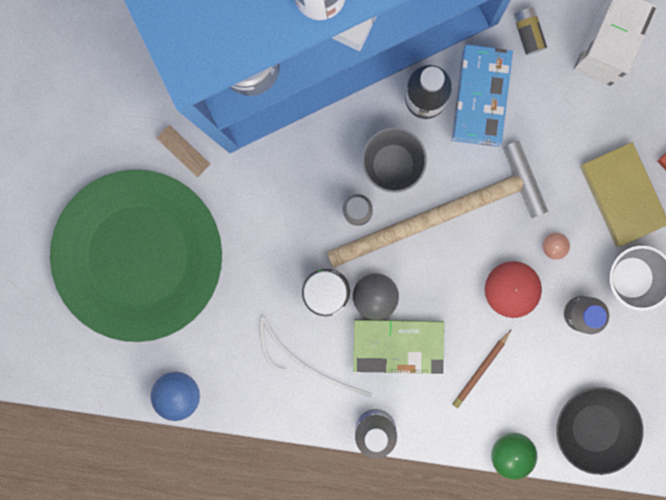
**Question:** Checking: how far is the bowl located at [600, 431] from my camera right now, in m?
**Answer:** 2.16

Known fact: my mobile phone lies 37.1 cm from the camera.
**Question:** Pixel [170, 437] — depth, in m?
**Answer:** 3

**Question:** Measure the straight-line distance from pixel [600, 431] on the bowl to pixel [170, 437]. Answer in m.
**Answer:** 1.1

